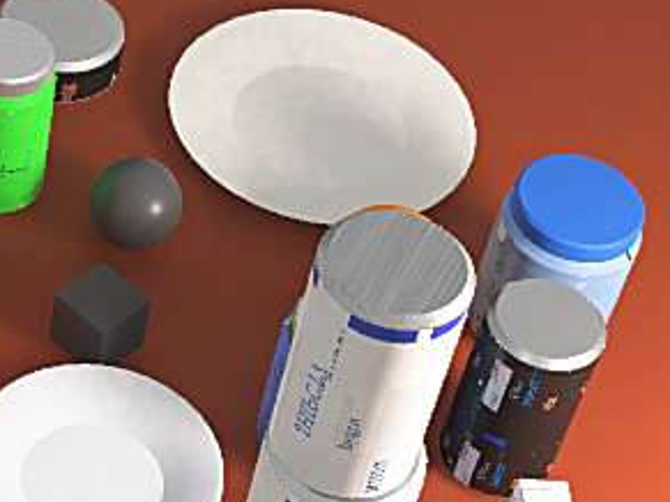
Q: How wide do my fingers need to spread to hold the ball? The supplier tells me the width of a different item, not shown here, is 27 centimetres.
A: 5 centimetres
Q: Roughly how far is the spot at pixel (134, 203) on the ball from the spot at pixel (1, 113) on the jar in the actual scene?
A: 10 centimetres
